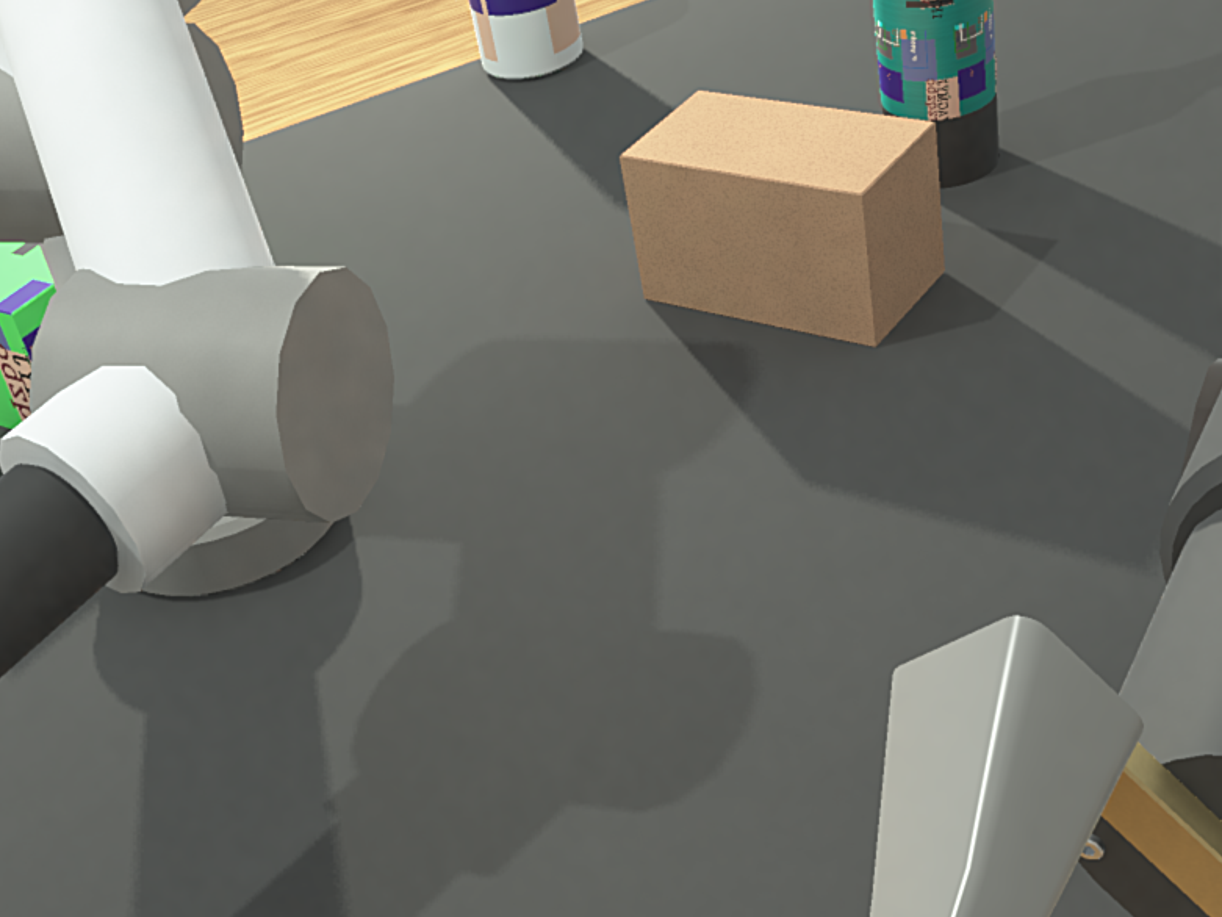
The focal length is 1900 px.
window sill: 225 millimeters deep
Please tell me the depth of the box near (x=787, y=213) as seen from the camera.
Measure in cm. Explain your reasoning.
Real span ≈ 10.7 cm
Endpoints: (767, 322), (796, 104)
Span in the image = √((796 - 767)² + (322 - 104)²) = 220 px
Distance = focal length · real span / span in the image = 1900 · 10.7 / 220 = 92.4 cm
